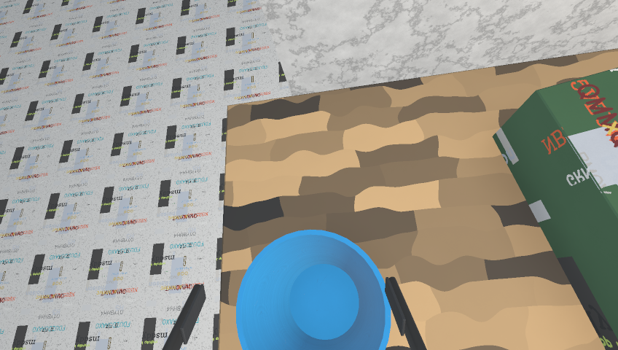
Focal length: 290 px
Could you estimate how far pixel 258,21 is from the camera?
Depth: 1354 mm.
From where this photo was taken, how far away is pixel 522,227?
228 mm.
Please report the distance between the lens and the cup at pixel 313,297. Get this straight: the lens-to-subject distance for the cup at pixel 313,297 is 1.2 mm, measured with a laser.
1.2 mm can't be right. It looks like about 230 mm.
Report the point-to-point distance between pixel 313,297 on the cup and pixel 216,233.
Close to 879 mm.
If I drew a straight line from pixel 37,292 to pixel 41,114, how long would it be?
My estimate is 812 mm.
